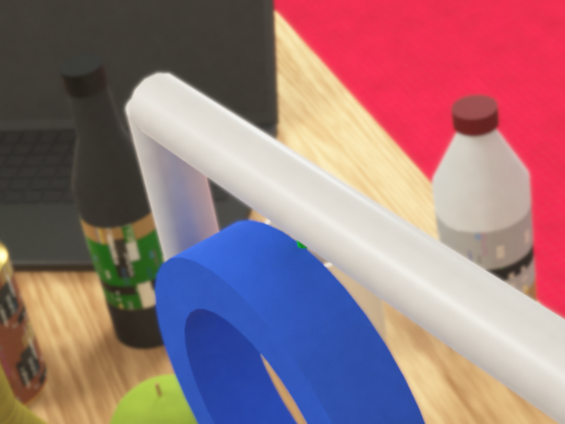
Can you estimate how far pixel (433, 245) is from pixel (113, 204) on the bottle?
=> Estimated: 632 millimeters.
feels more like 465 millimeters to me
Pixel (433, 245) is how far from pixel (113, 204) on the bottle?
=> Roughly 632 millimeters.
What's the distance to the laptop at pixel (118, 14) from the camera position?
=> About 1237 millimeters from the camera.
